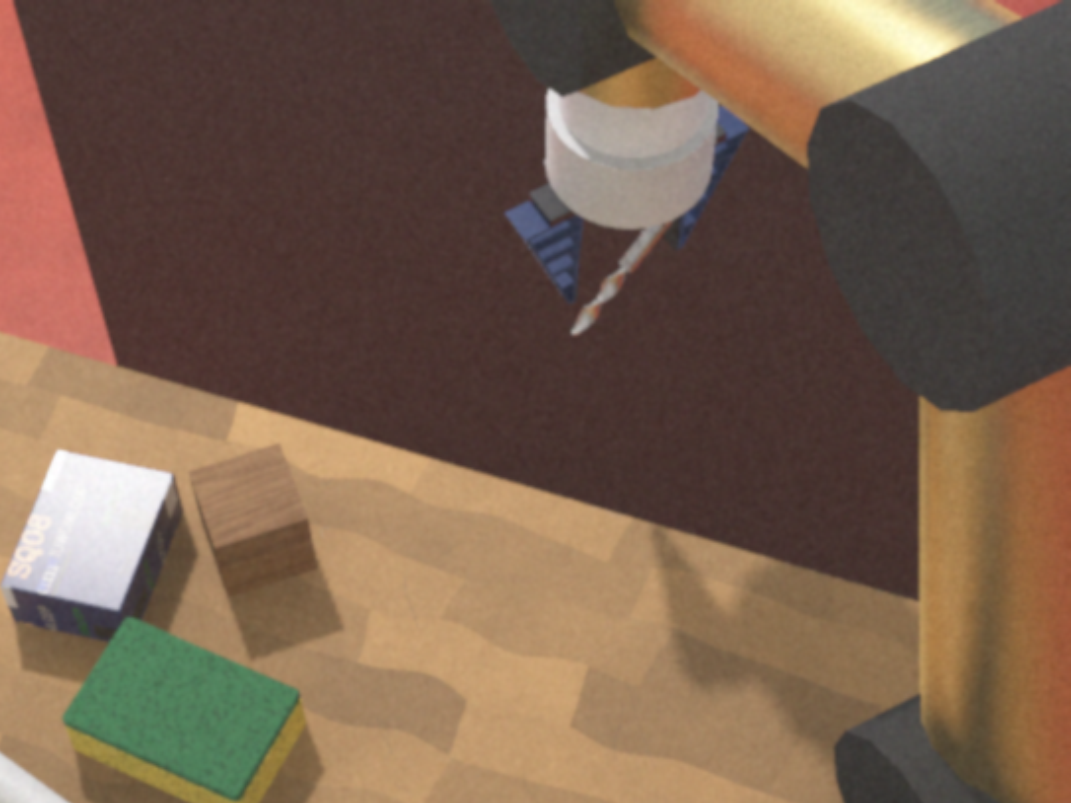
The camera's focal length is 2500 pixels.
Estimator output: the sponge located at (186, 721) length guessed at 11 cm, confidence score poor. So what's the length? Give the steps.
Depth ≈ 120.3 cm
Edges: (89, 675), (281, 763)
Size in pixels = √((281 − 89)² + (763 − 675)²) = 211 px
Real size = depth × size in pixels ÷ focal length = 120.3 × 211 ÷ 2500 = 10.2 cm
